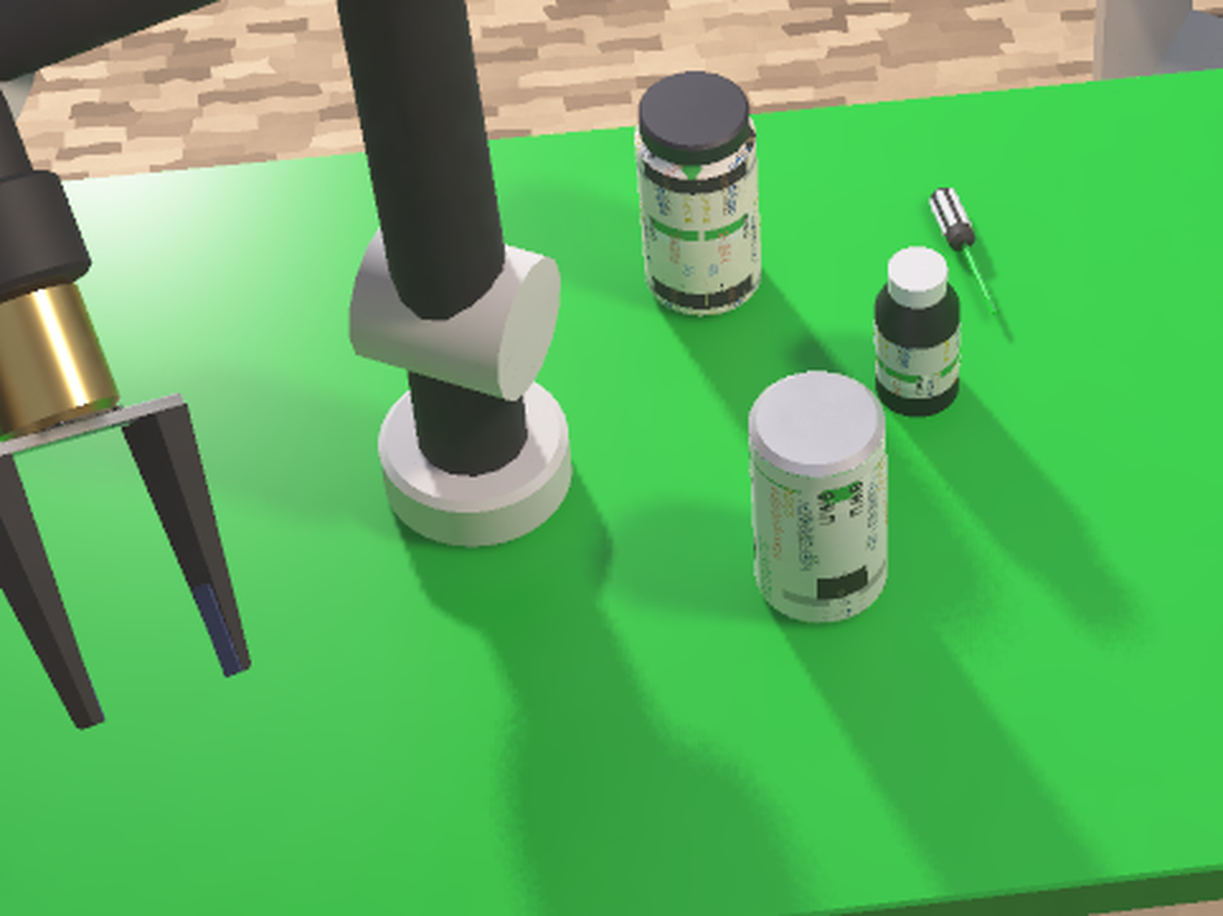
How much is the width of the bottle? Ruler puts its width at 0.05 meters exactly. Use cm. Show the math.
Actual size ≈ 5.0 cm (given)
So the width is 5.0 cm.
